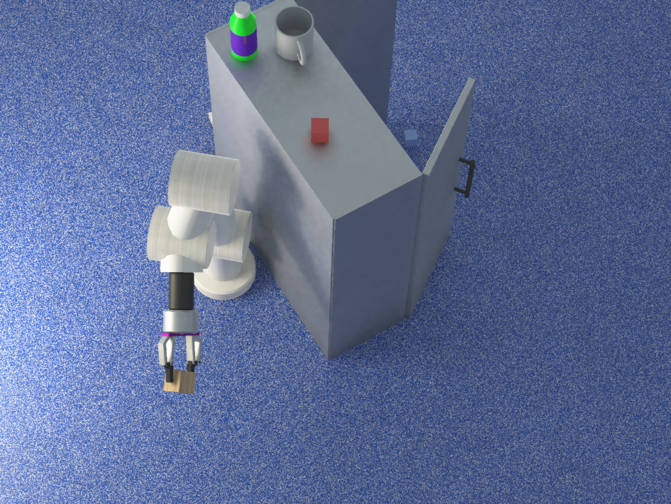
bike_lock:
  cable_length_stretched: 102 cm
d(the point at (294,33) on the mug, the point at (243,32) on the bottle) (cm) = 14
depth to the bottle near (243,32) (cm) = 298
